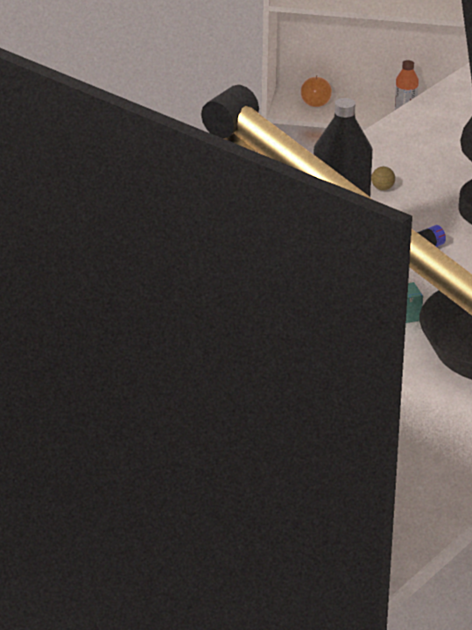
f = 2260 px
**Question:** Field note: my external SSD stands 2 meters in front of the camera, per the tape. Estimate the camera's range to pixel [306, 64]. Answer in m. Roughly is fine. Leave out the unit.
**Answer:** 5.7

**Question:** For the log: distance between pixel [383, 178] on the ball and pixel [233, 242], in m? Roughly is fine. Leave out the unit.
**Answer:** 1

